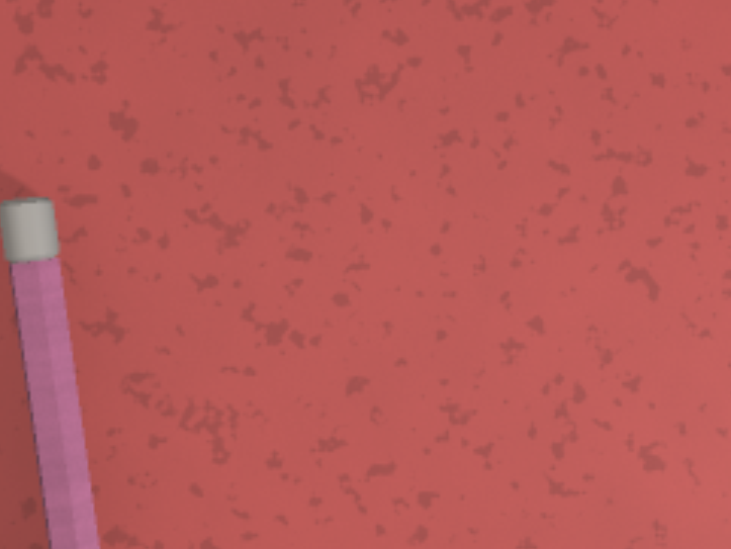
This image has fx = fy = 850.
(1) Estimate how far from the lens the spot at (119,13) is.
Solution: The depth is 166 mm.
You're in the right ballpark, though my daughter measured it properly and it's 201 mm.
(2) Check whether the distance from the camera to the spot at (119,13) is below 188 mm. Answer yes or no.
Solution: no
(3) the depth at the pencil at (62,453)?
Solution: Depth: 201 mm.
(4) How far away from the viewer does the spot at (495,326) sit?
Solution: It's 205 mm away.
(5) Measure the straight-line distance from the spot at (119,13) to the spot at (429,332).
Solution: Straight line: 104 mm.
